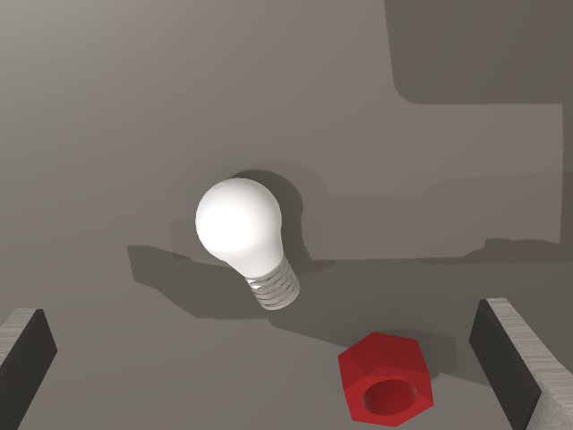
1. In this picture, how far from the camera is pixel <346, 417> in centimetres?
about 16.5 cm
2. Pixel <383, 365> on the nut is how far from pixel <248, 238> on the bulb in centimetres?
about 6.1 cm
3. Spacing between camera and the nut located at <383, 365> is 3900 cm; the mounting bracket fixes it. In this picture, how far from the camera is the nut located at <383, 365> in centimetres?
I think there's been a mix-up: it looks like 13.2 cm, not 3900 cm.
